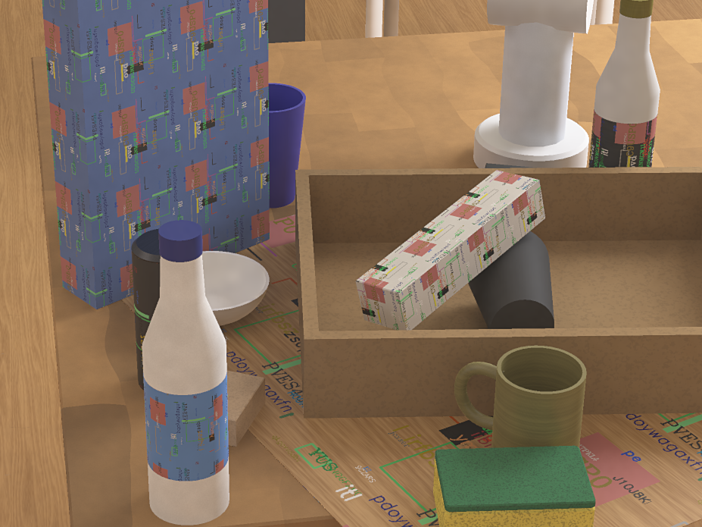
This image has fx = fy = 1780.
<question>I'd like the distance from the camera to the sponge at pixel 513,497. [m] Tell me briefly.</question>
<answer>That's 1.28m.</answer>
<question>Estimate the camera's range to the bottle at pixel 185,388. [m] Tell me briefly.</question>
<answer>The depth is 1.25m.</answer>
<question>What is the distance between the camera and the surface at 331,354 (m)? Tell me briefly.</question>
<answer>That's 1.41m.</answer>
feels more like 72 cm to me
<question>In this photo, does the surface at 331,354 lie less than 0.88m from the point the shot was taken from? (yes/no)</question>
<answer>No</answer>
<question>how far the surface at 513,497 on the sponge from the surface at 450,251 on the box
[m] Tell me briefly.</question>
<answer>It's about 0.26m.</answer>
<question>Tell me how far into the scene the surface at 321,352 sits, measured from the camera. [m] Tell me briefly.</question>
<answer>The depth is 1.4m.</answer>
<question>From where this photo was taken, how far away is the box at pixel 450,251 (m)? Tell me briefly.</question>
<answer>It's 1.46m away.</answer>
